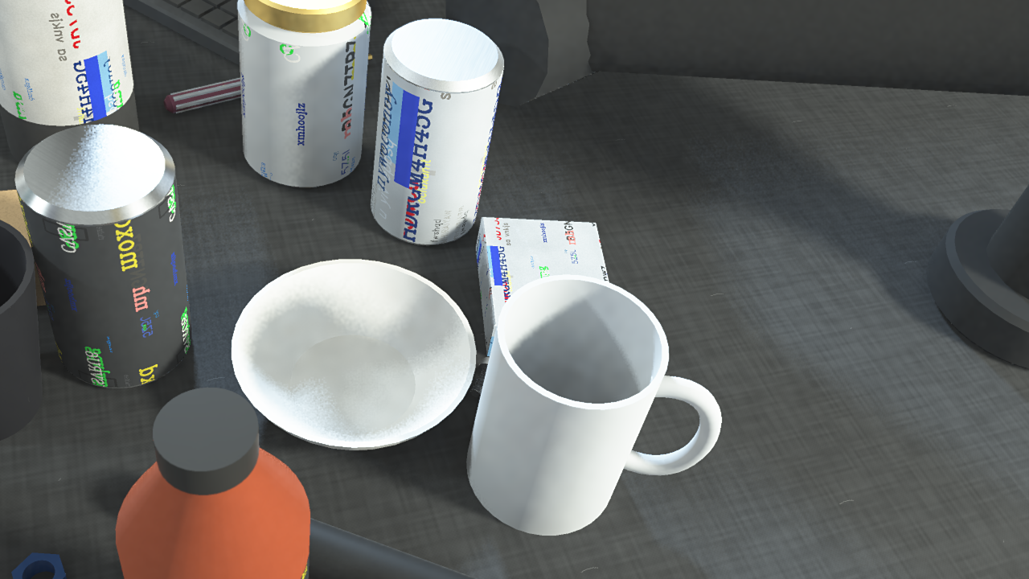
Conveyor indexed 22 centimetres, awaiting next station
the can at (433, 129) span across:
6.4 centimetres
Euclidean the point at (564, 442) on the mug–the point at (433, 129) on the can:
19.9 centimetres
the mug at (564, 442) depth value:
43.9 centimetres
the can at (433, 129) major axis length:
13.2 centimetres
